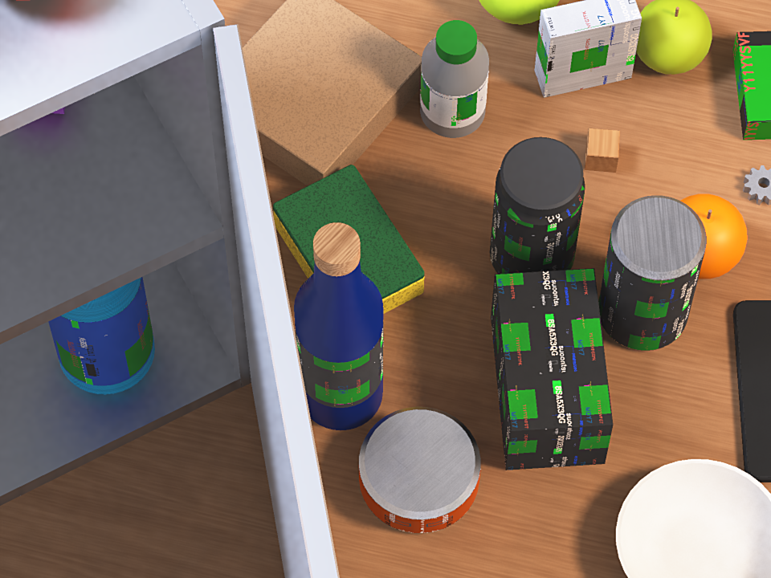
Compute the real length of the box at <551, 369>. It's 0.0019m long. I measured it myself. Roughly 0.14m. The 0.0019m figure must have the wrong number or unit.
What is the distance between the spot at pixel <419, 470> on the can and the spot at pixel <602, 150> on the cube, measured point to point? approximately 0.3m
